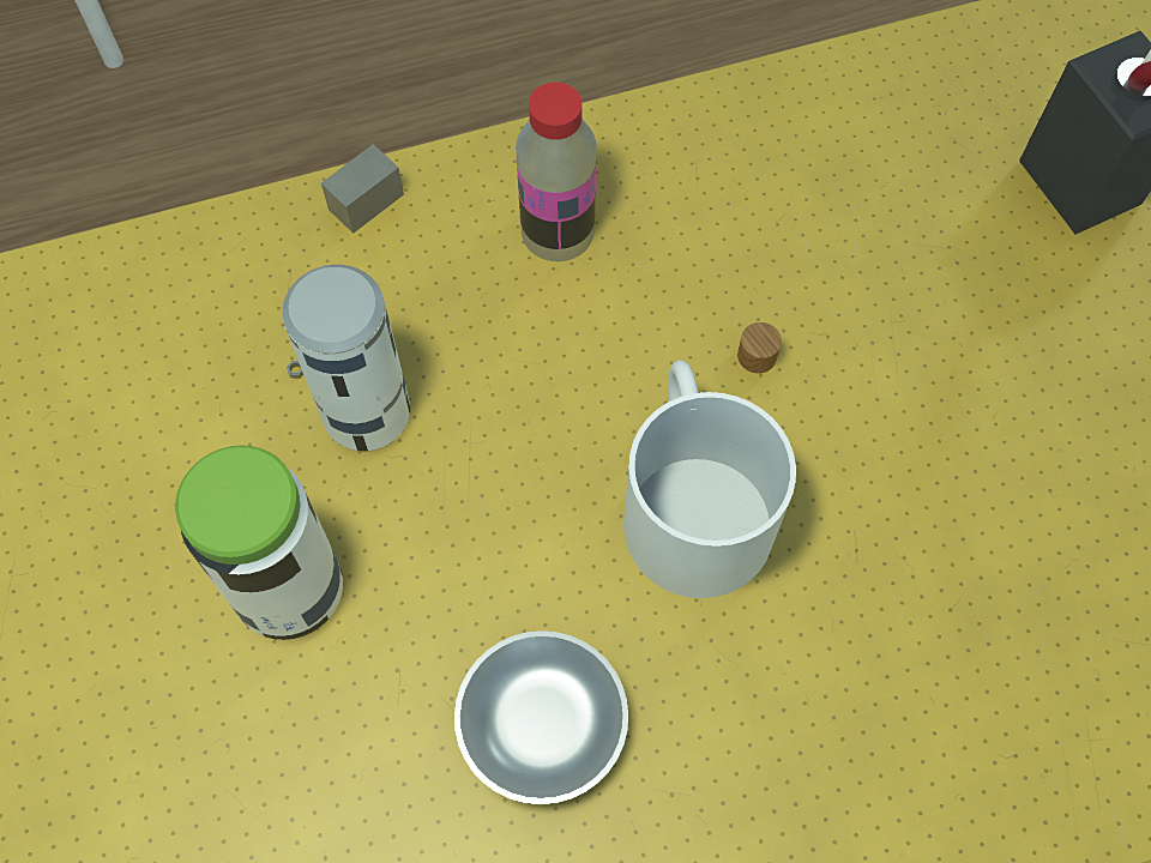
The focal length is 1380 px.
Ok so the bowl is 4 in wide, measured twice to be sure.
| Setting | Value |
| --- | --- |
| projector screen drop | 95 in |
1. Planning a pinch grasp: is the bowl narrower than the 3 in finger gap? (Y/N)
N.
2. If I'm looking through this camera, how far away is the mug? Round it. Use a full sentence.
Along the camera's viewing axis, the mug is 35 in out.
